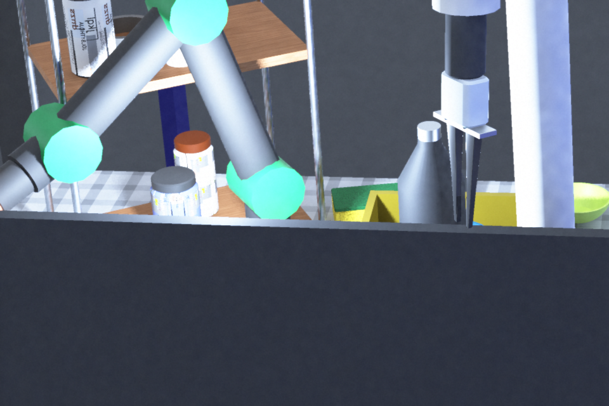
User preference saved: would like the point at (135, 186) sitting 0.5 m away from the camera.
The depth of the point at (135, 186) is 3 m.
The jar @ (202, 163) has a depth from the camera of 2.8 m.
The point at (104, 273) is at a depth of 2.3 m.
